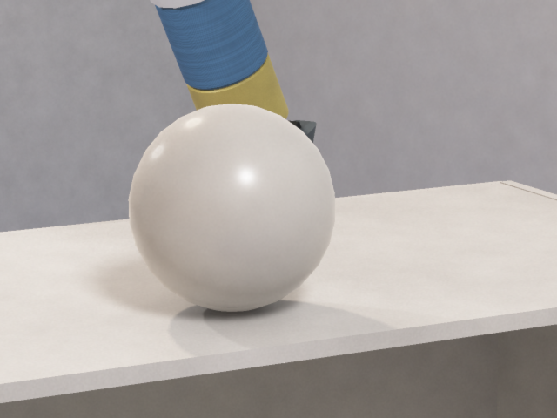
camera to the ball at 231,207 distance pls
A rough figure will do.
56 cm
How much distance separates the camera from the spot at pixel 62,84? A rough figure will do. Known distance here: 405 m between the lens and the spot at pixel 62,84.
Roughly 405 cm. The 405 m figure must have the wrong number or unit.
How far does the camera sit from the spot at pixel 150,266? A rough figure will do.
58 cm
